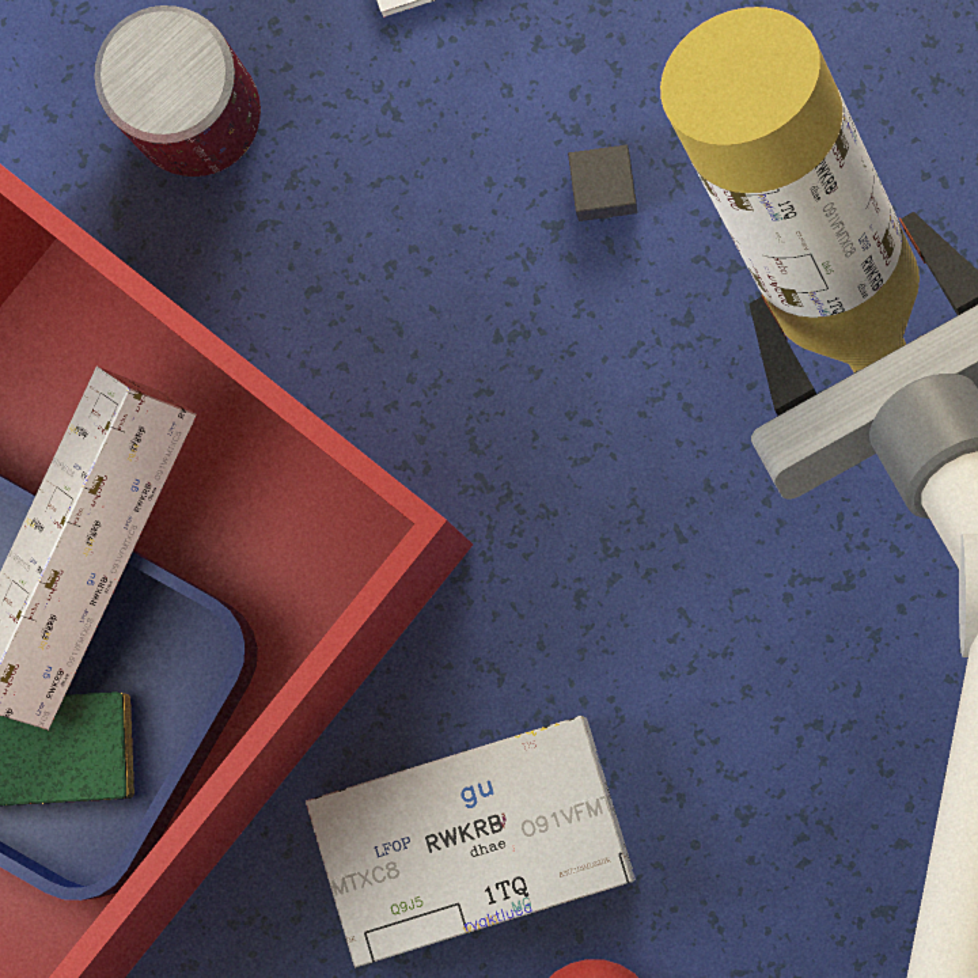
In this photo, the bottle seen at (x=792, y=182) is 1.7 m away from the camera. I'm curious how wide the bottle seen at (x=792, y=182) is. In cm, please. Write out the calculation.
Distance from the camera = 170.0 cm (given)
Edge pixels: (726, 224), (867, 153)
Apparent size = √((867 - 726)² + (224 - 153)²) = 158 px
Focal length ≈ 3590 px
Real size = distance from the camera × apparent size / focal length = 170.0 × 158 / 3590 = 7.5 cm
